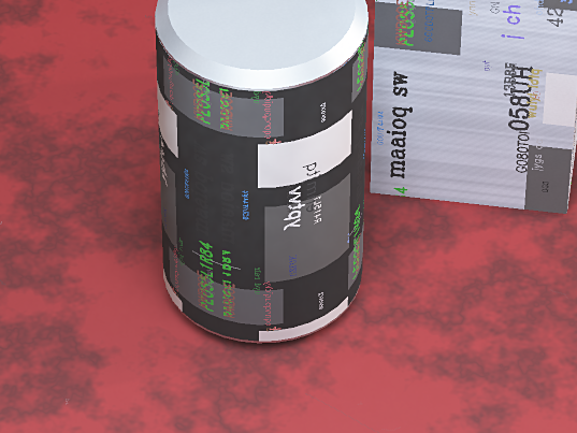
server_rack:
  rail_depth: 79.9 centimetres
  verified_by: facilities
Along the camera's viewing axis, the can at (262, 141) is 108.3 centimetres out.
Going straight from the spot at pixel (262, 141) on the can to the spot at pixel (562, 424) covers 13.9 centimetres.
